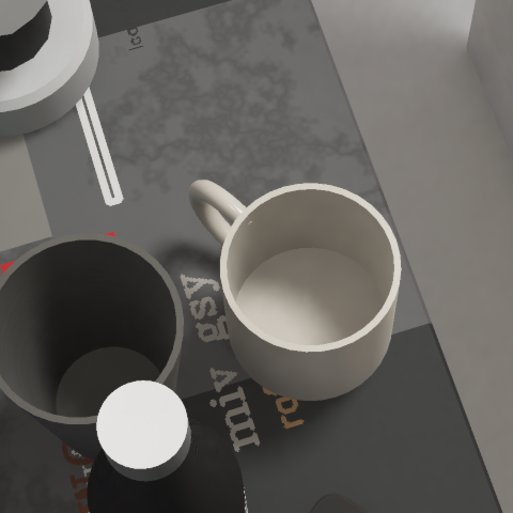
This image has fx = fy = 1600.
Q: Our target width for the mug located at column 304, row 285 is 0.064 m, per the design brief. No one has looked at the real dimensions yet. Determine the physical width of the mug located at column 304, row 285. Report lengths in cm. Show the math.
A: Depth ~ 71.1 cm
Endpoints: (223, 301), (398, 250)
Span in pixels = sqrt((398 - 223)**2 + (301 - 250)**2) = 182 px
Real span = depth * span in pixels / focal length = 71.1 * 182 / 1600 = 8.1 cm
